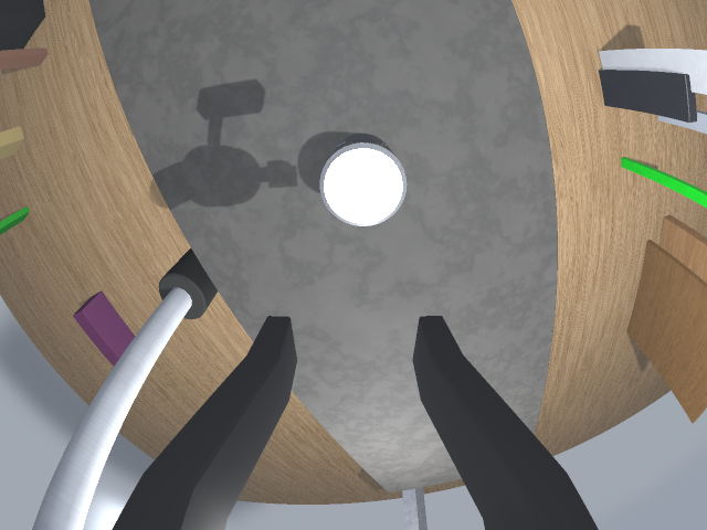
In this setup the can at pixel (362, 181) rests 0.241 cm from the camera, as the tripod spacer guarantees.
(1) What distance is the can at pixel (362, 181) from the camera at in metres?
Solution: I think there's been a mix-up: it looks like 0.241 m, not 0.241 cm.
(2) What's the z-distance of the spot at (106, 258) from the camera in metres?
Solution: 1.506 m from the camera.
